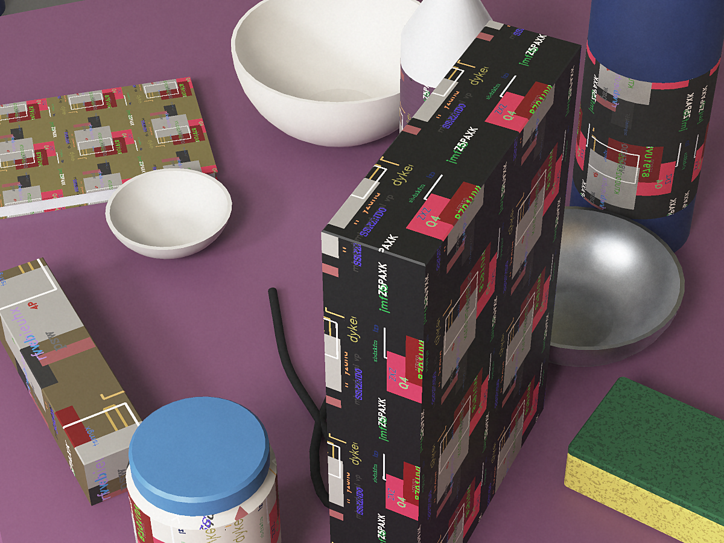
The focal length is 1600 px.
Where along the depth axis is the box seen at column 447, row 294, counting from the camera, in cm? 75.8
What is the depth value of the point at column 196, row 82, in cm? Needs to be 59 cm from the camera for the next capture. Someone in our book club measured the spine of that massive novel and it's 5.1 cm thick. 129.3
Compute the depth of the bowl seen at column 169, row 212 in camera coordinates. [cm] 116.8
